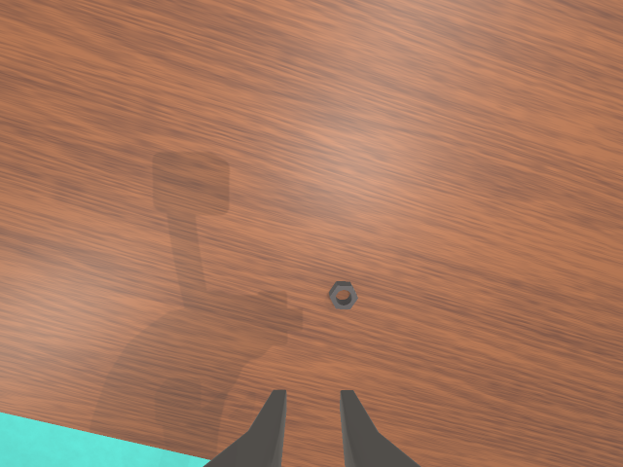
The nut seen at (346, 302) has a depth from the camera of 315 millimeters.
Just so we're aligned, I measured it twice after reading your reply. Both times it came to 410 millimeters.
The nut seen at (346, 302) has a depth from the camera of 410 millimeters.
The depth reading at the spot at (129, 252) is 402 millimeters.
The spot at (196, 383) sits 444 millimeters from the camera.
